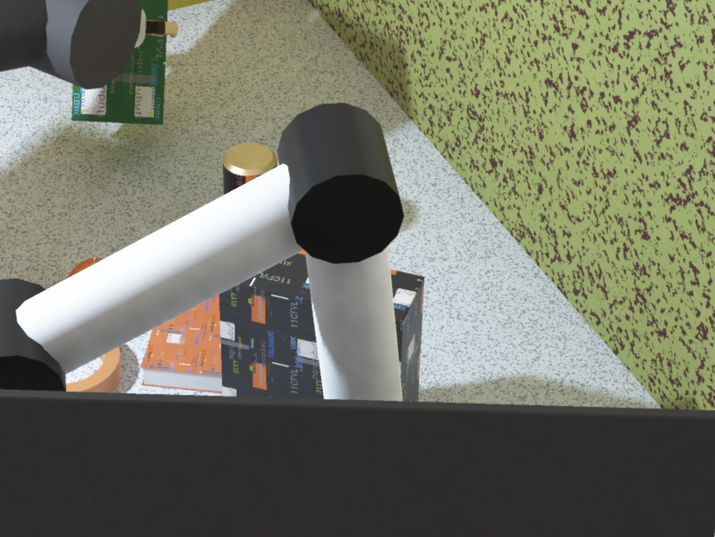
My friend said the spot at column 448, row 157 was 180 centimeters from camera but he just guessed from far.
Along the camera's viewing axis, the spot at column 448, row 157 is 215.9 centimeters out.
